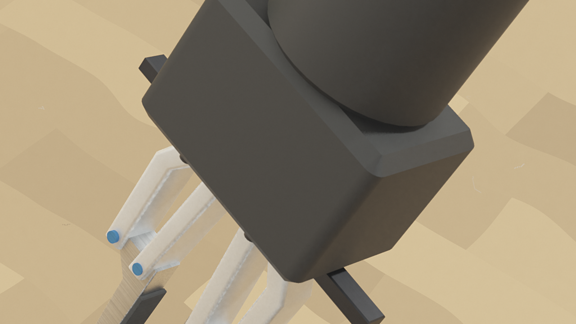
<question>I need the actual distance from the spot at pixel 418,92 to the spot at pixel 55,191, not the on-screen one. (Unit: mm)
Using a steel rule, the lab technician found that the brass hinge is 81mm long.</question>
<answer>546</answer>
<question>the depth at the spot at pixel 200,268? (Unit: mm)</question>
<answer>975</answer>
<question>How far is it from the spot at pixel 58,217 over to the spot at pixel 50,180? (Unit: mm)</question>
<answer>29</answer>
